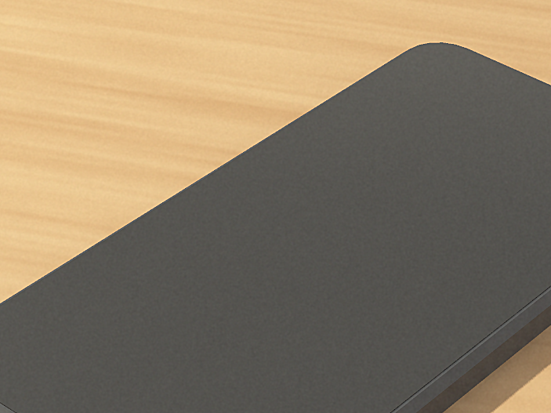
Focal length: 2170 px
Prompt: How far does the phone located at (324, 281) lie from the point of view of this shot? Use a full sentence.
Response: The phone located at (324, 281) is at a depth of 38 centimetres.

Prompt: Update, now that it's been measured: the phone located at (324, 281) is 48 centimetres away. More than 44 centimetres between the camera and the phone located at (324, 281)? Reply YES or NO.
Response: YES

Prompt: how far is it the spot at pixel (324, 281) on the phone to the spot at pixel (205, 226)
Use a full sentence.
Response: As the crow flies, the spot at pixel (324, 281) on the phone to the spot at pixel (205, 226) is 3 centimetres.

